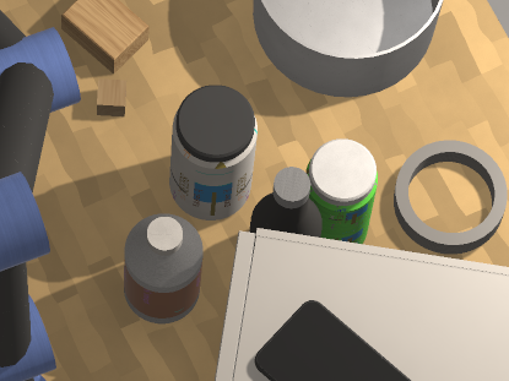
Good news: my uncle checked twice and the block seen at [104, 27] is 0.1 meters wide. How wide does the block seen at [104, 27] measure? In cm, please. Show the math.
True span = 10.0 cm (from the question)
So the width is 10.0 cm.
